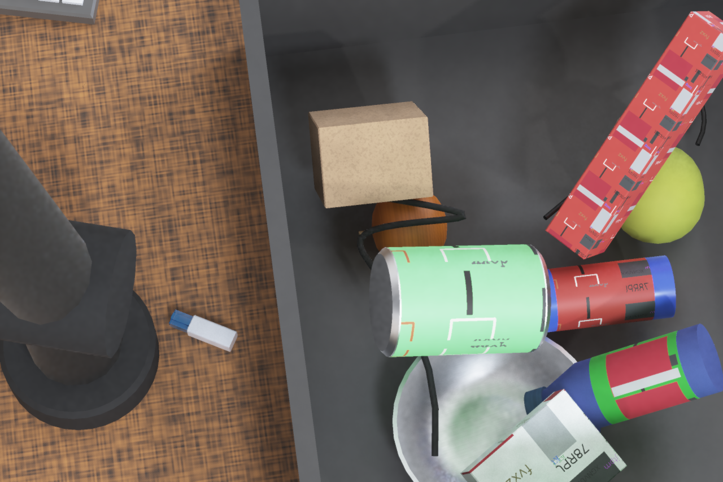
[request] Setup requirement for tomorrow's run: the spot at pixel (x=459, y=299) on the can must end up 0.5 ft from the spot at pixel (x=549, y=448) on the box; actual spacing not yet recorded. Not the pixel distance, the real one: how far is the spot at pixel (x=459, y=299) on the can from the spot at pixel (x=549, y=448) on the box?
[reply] around 0.4 ft
